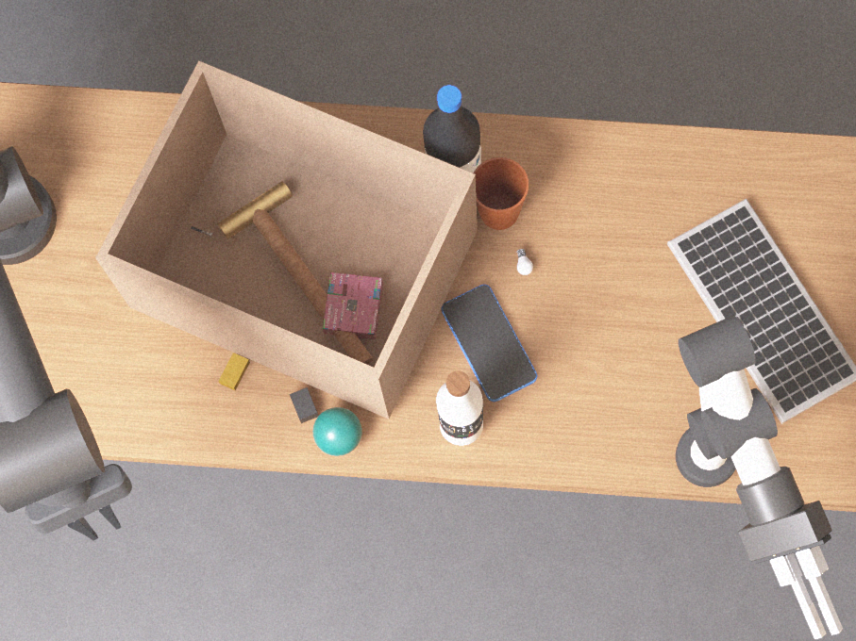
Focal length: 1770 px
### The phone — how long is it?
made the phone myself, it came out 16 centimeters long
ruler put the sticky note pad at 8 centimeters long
16 centimeters

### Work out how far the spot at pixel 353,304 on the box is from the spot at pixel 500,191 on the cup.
roughly 28 centimeters

